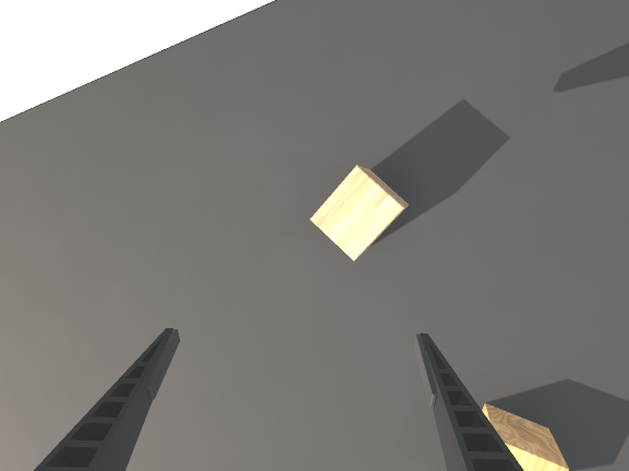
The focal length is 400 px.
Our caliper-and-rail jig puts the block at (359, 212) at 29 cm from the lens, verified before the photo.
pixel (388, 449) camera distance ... 37.6 cm
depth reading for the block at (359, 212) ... 29 cm
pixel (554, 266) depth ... 32.1 cm
